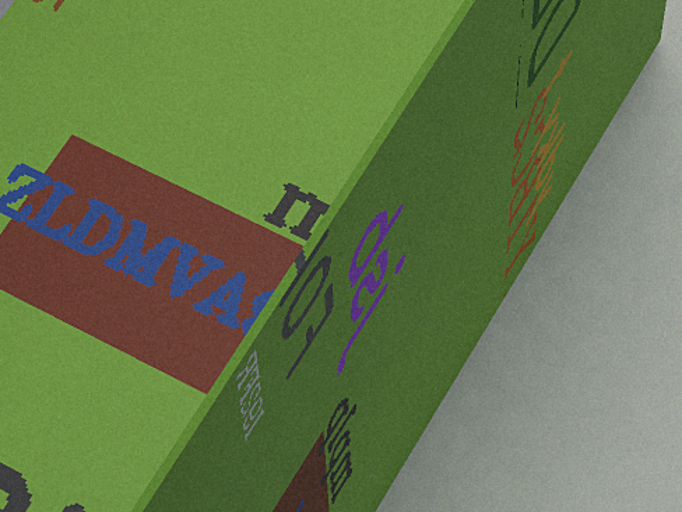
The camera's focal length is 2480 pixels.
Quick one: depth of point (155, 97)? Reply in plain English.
That's 26.8 cm.
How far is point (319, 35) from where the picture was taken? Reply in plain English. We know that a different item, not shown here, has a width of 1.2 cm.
27.1 cm, roughly.
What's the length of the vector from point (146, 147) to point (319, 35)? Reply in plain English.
I get 2.3 cm.
